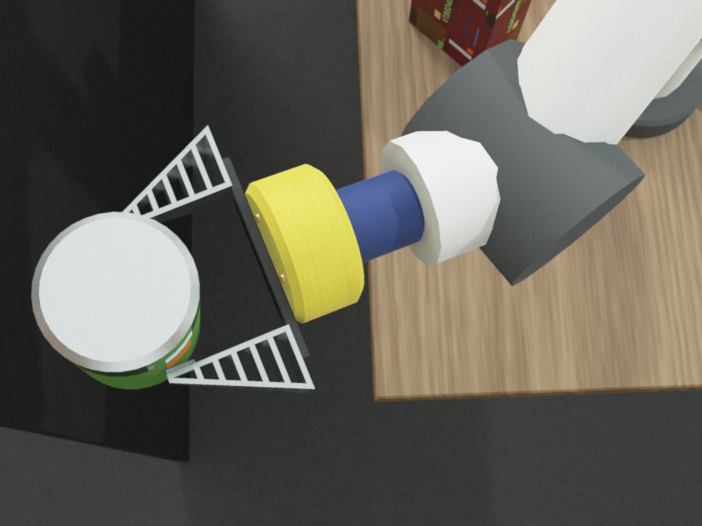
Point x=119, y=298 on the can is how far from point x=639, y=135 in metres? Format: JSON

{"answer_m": 0.597}

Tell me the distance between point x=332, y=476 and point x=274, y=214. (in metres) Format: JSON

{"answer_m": 1.23}

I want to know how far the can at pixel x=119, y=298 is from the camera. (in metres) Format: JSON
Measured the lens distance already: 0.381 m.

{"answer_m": 0.381}

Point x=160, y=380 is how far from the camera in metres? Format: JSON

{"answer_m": 0.468}

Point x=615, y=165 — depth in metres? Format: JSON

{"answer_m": 0.447}

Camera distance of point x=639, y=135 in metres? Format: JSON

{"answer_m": 0.817}

